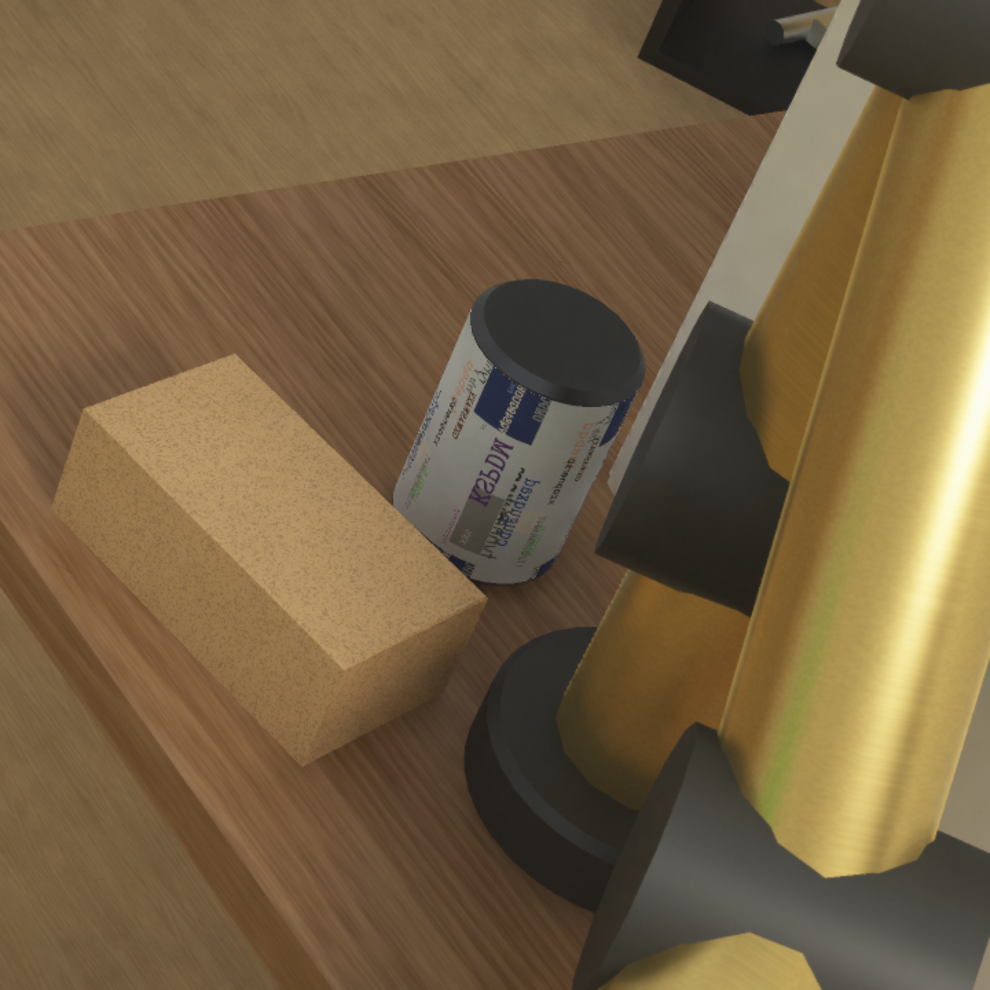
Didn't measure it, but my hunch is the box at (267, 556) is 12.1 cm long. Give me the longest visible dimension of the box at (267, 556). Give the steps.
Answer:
Distance ≈ 105.5 cm
Opposite edges: (111, 399), (417, 705)
Apparent span = √((417 − 111)² + (705 − 399)²) = 433 px
Focal length ≈ 2760 px
Actual span = distance × apparent span ÷ focal length = 105.5 × 433 ÷ 2760 = 16.6 cm
